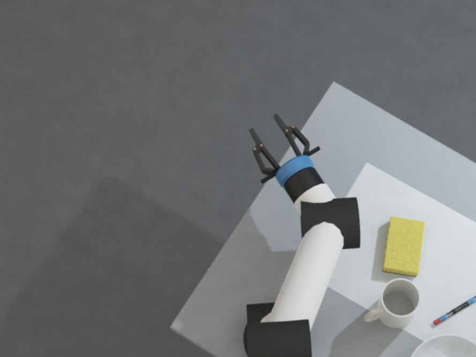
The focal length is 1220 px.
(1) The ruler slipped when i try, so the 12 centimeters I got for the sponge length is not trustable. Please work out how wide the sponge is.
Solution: Around 7 centimeters across.
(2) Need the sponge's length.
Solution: About 11 centimeters.
